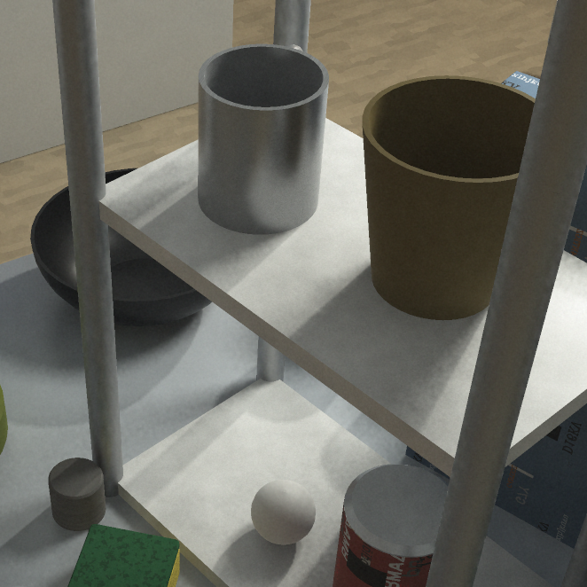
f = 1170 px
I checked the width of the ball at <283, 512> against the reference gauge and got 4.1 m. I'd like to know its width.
4.1 m can't be right. It looks like about 4.1 cm.
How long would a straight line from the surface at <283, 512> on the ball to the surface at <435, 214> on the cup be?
28.5 cm
